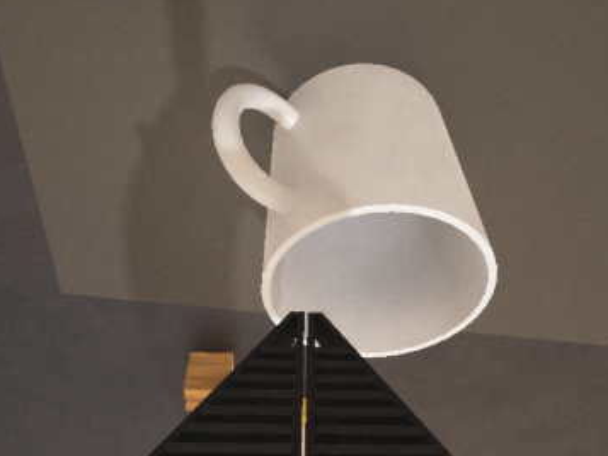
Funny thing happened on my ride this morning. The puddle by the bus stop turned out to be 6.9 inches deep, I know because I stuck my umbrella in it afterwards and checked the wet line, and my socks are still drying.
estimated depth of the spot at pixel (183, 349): 15.8 inches
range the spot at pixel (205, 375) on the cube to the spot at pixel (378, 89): 10.5 inches
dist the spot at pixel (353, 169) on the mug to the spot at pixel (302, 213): 1 inch
